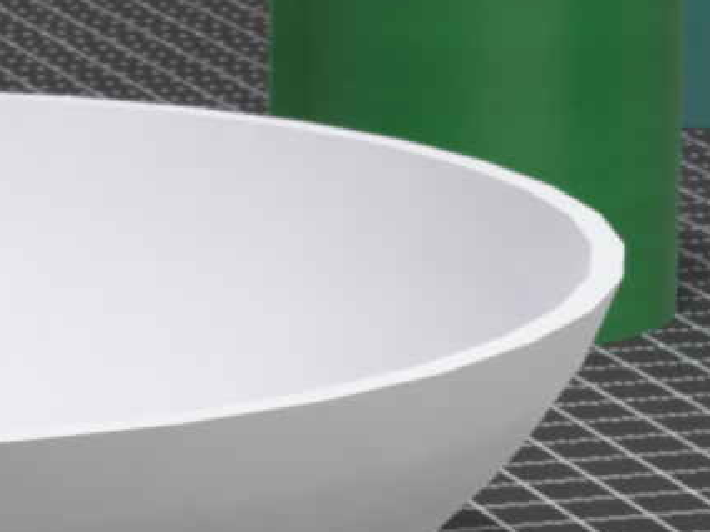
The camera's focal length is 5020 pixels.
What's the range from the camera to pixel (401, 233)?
526 mm
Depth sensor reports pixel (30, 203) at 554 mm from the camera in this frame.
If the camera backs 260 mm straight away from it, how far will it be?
814 mm
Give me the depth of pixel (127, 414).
533 mm
